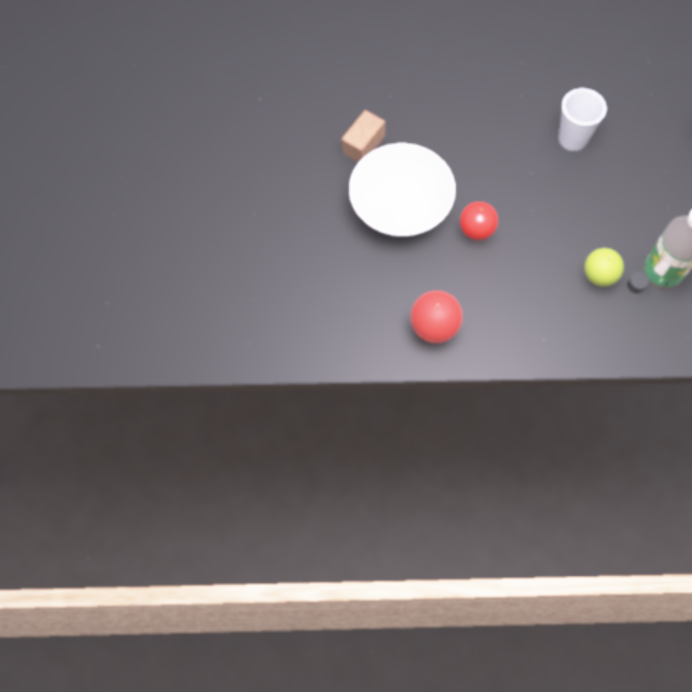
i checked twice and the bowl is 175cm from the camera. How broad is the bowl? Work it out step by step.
Distance from the camera = 175.0 cm (your figure)
Edge pixels: (351, 190), (453, 190)
Size in pixels = 453 - 351 = 102 px
Focal length ≈ 820 px
Real size = distance from the camera × size in pixels / focal length = 175.0 × 102 / 820 = 21.8 cm
